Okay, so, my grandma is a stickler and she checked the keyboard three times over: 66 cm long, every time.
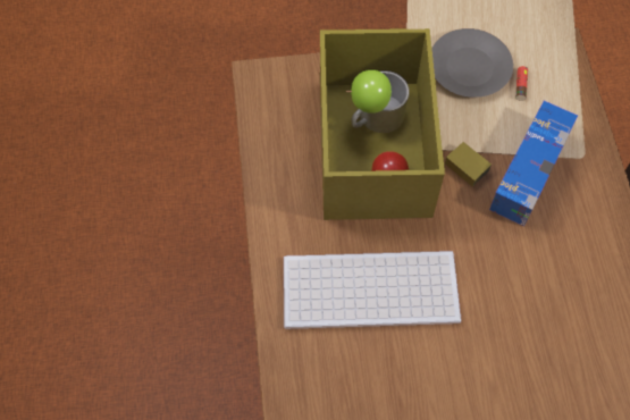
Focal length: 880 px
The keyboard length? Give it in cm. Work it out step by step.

Physical span = 66.0 cm (as stated)
So the length is 66.0 cm.
